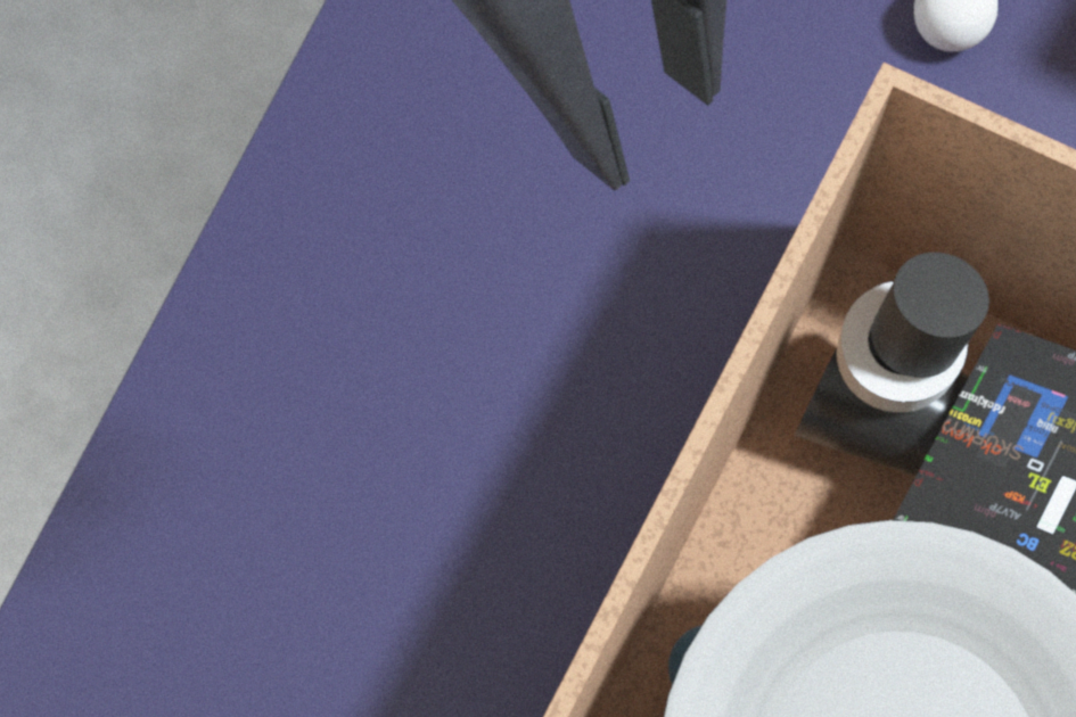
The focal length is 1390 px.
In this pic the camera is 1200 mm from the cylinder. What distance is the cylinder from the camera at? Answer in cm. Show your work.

Depth ≈ 120.0 cm (given)
So the depth is 120.0 cm.
